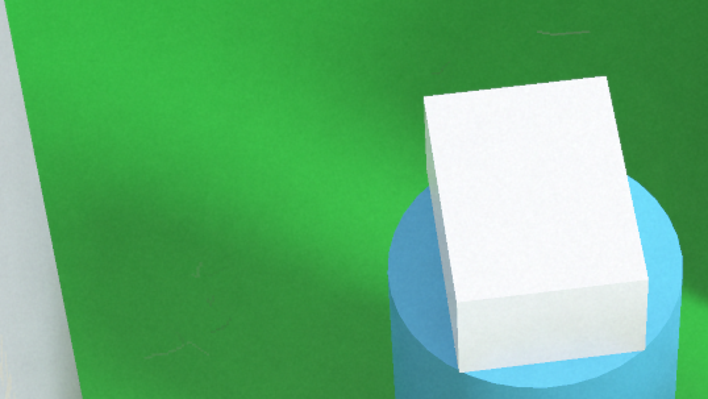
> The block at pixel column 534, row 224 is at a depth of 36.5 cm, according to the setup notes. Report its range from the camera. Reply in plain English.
Using the given value, 36.5 cm.
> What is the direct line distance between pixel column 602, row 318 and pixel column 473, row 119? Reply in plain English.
I get 2.9 cm.
